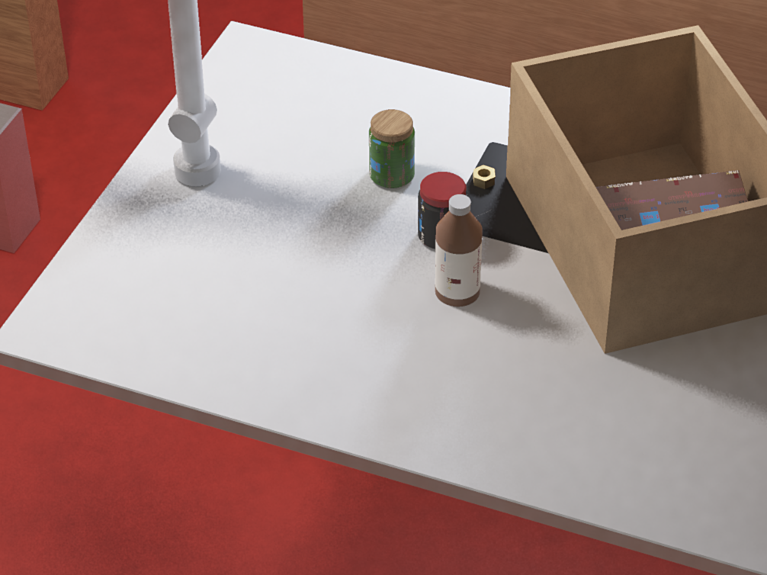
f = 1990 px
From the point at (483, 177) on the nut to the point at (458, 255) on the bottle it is 0.3 m.
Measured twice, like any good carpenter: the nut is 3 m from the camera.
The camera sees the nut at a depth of 3 m.
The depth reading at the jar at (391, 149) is 2.9 m.
